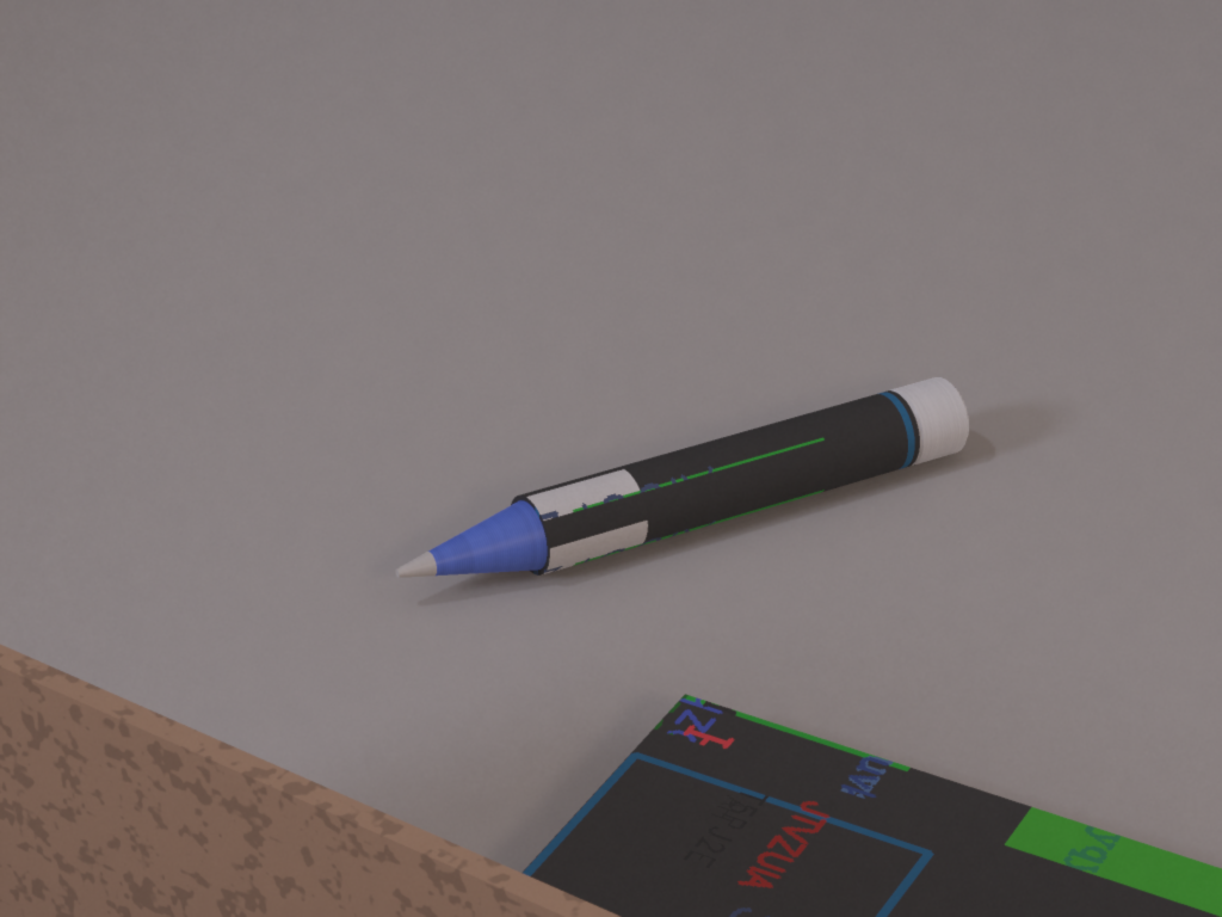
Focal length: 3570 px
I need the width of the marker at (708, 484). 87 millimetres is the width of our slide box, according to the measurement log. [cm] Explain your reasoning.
Distance: about 78.9 cm
Edge pixels: (670, 453), (692, 530)
Span in the image = sqrt((692 - 670)^2 + (530 - 453)^2) = 80 px
True span = distance * span in the image / focal length = 78.9 * 80 / 3570 = 1.8 cm
